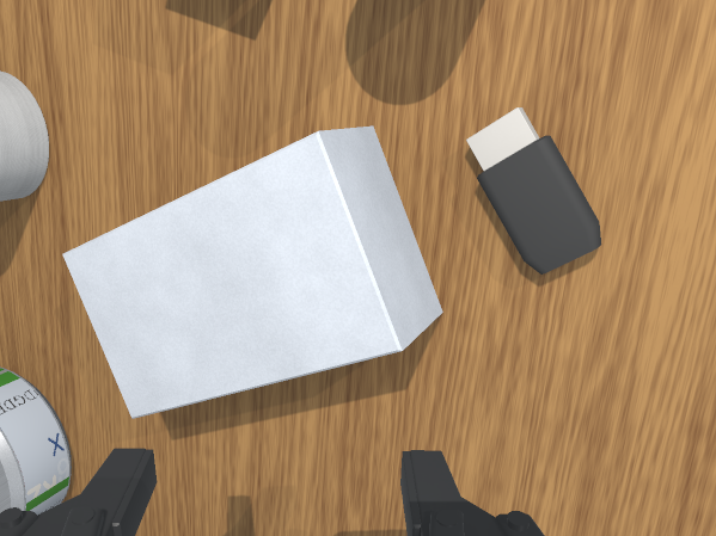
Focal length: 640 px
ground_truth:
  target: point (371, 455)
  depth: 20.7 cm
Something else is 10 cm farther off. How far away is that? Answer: 30.7 cm
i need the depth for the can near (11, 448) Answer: roughly 24.7 cm
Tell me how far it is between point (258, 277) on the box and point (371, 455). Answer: roughly 7.7 cm
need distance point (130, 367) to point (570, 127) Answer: roughly 14.4 cm
